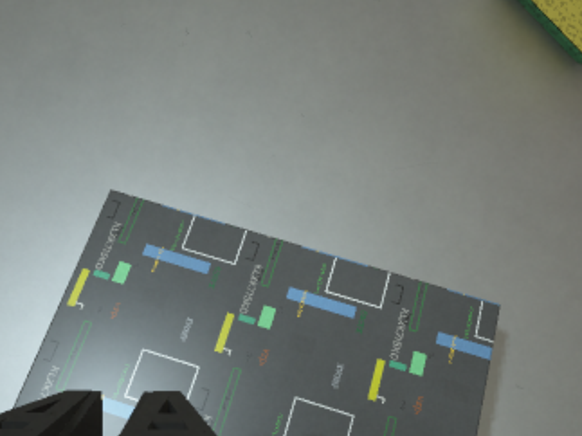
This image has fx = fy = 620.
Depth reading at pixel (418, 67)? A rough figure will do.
31 cm
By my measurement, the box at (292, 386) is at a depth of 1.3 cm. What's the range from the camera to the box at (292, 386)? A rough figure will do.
That 1.3 cm doesn't fit this picture. I'd estimate 20 cm.
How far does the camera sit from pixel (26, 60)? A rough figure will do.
30 cm
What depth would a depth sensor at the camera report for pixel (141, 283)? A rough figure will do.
21 cm
